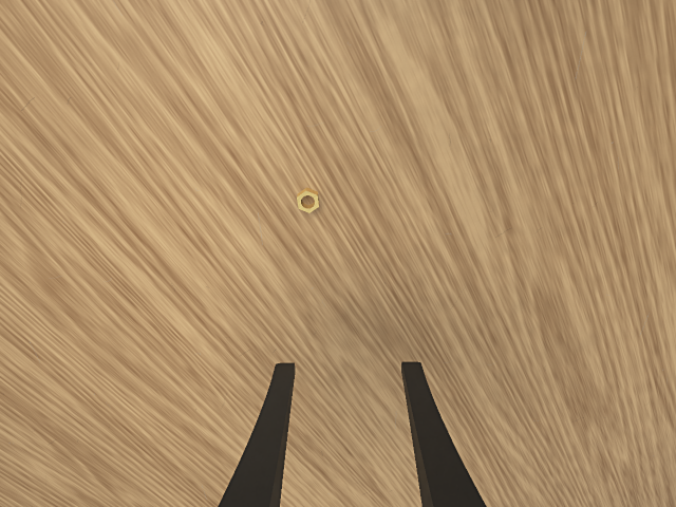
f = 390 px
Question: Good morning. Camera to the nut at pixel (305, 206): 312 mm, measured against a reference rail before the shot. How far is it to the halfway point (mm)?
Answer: 156 mm

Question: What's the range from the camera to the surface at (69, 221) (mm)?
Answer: 320 mm

